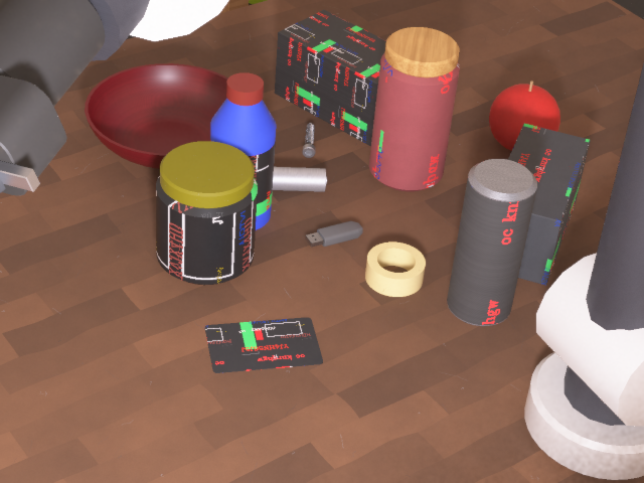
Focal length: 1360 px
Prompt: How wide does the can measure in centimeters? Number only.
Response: 5.1

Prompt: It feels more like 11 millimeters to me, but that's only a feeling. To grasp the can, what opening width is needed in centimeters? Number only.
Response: 5.1

